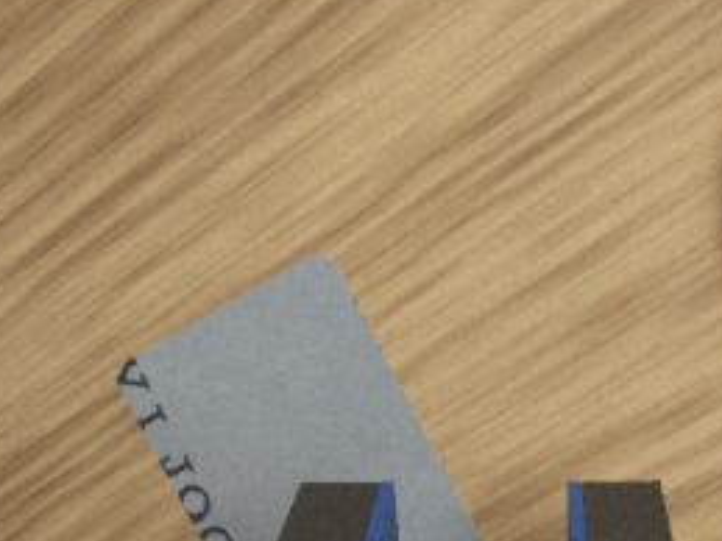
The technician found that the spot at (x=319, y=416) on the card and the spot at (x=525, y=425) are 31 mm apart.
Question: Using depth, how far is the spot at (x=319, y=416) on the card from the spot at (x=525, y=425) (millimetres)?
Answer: 31 mm

